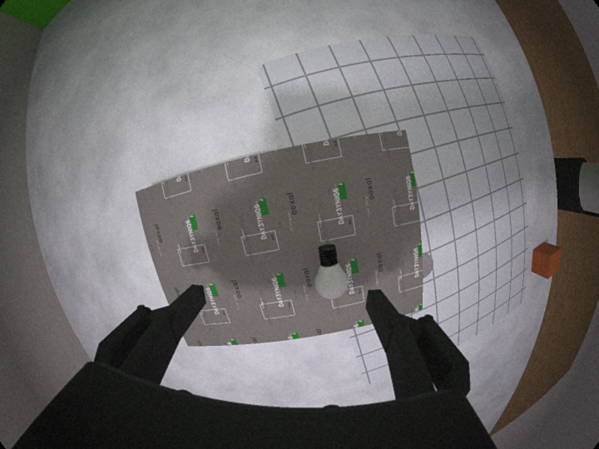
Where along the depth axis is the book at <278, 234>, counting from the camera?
Somewhere near 0.158 m.
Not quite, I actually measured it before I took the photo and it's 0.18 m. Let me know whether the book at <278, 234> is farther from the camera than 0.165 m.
Yes
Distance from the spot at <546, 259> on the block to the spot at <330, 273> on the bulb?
I get 0.327 m.
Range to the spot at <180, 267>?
That's 0.186 m.
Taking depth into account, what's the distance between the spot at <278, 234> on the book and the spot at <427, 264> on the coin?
0.158 m
